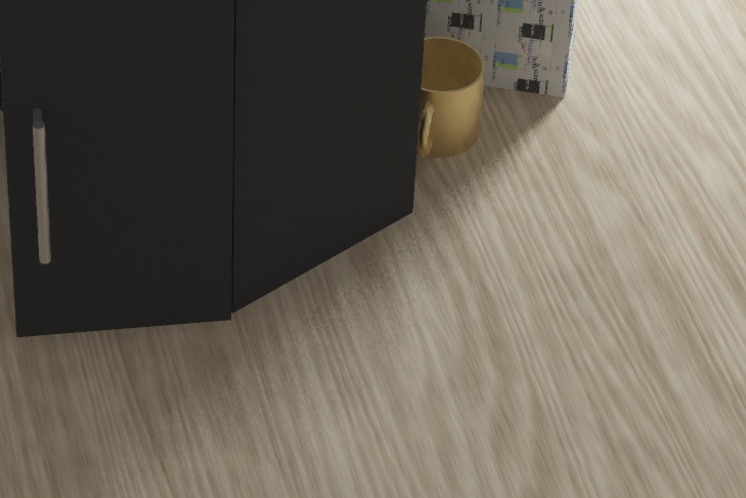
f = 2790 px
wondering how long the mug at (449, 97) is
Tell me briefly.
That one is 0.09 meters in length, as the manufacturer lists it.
Along its longest axis, the mug at (449, 97) measures 0.09 meters.
